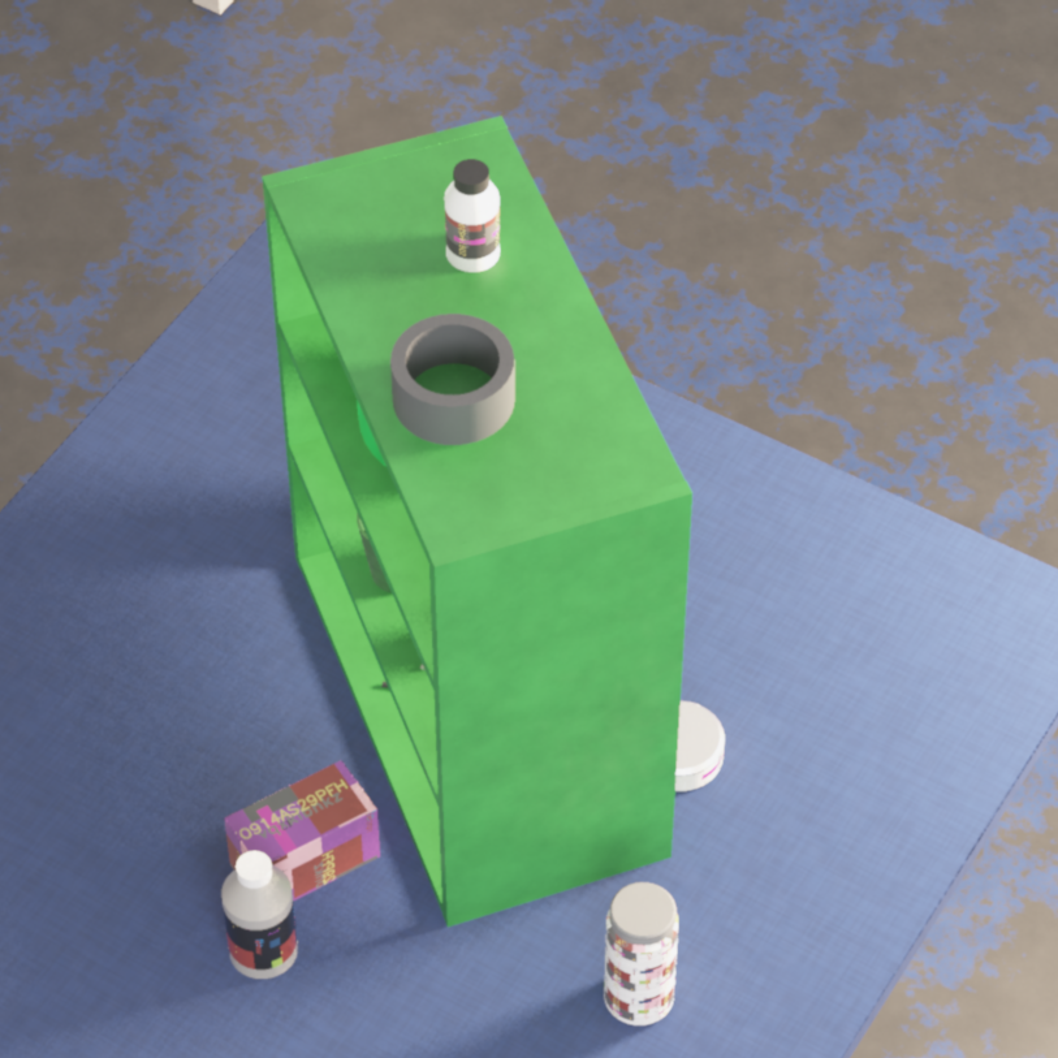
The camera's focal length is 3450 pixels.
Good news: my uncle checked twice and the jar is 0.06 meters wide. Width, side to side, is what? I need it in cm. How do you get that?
Actual size = 6.0 cm, as given
There's nothing to calculate: the width is 6.0 cm.
